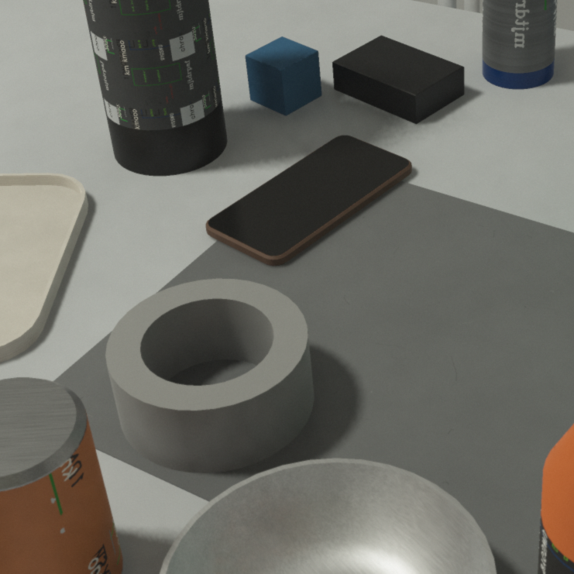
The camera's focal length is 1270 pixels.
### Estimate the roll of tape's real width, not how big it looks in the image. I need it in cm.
I'd say 11 cm.

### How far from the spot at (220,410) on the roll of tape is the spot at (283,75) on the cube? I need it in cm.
approx 38.8 cm

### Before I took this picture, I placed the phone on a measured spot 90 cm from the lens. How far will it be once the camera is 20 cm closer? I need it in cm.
That comes to 70 cm.

